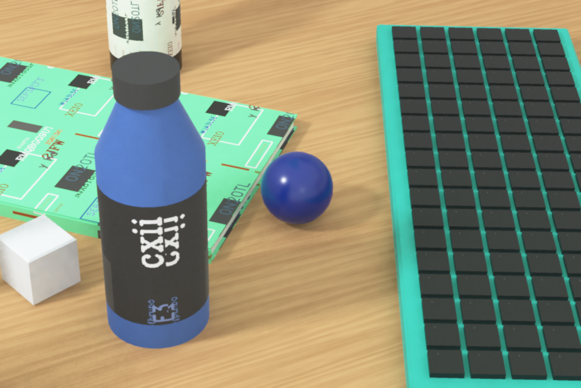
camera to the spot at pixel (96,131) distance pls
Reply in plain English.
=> The spot at pixel (96,131) sits about 78.1 centimeters away.
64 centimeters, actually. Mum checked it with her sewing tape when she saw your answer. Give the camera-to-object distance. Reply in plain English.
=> The stated value is 64 centimeters.
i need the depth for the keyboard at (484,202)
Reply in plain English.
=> Depth: 58.6 centimeters.
